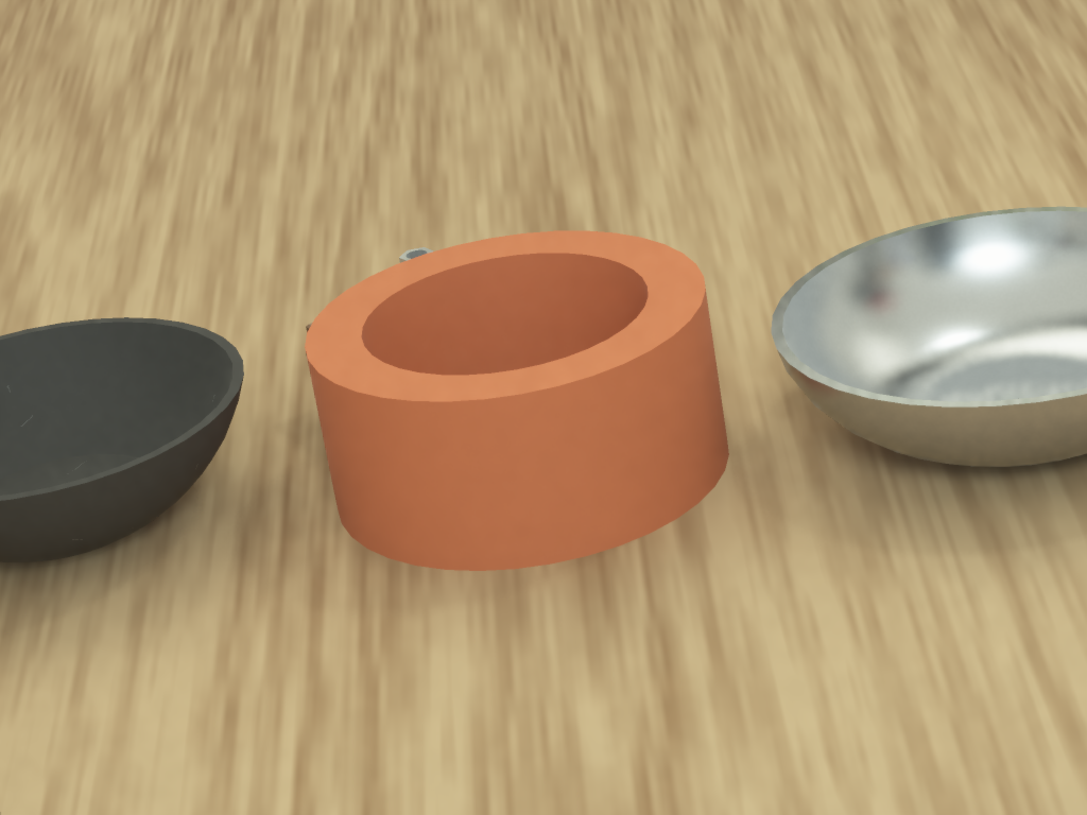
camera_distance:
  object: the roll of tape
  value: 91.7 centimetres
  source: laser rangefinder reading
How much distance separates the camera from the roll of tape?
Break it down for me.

Distance = 91.7 cm (from the question)
Answer: 91.7 cm
